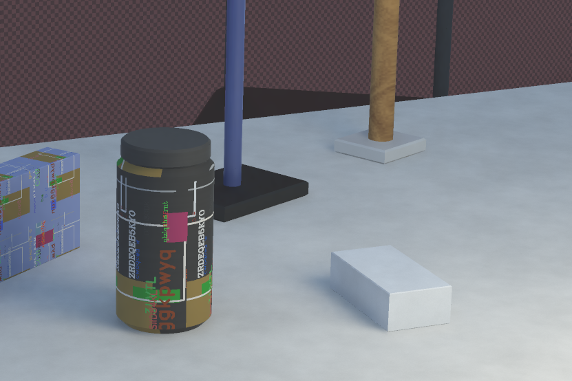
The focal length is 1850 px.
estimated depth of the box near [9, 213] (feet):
5
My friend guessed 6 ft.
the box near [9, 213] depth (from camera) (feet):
5
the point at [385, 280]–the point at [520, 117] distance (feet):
2
